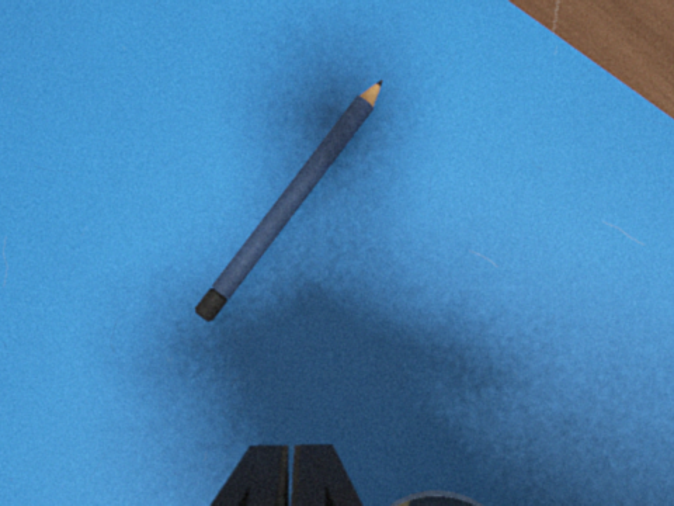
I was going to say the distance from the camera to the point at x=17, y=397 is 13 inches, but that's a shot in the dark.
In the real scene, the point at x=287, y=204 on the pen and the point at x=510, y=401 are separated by 4 inches, point to point.
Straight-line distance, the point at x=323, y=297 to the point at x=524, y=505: 3 inches.
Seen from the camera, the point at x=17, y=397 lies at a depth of 10 inches.
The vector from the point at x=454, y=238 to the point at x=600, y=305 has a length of 2 inches.
